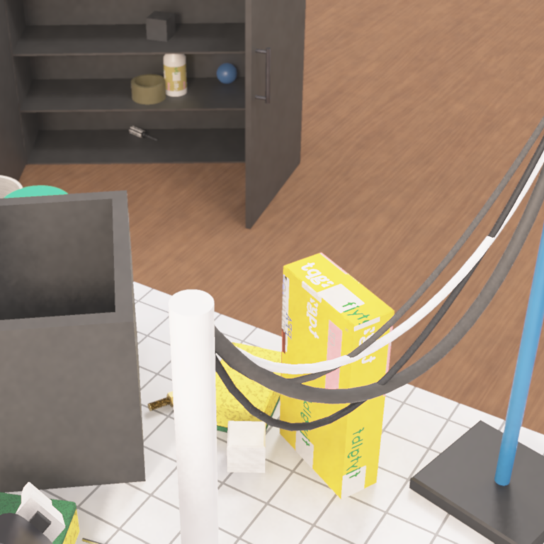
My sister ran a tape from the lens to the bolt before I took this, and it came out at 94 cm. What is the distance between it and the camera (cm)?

That's given as 94 cm.

